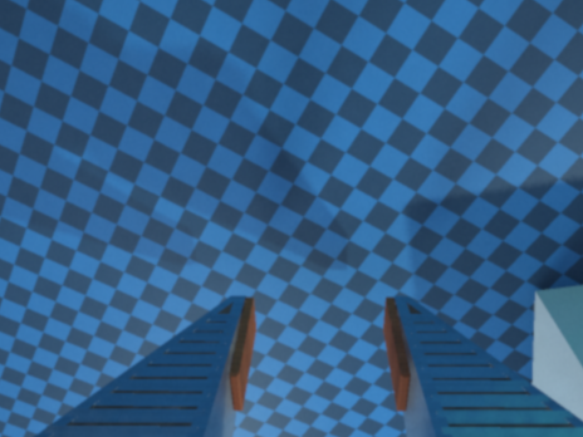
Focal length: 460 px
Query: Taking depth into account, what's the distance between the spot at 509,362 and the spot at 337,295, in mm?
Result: Estimated: 67 mm.
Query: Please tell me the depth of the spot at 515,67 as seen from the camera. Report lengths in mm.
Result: Roughly 113 mm from the viewpoint.
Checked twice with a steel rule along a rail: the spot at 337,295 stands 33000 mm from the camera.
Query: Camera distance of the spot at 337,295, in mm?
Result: Roughly 153 mm. The 33000 mm figure must have the wrong number or unit.
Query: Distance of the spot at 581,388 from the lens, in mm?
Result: Looks like 121 mm.
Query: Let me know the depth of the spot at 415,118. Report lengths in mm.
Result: Roughly 122 mm.
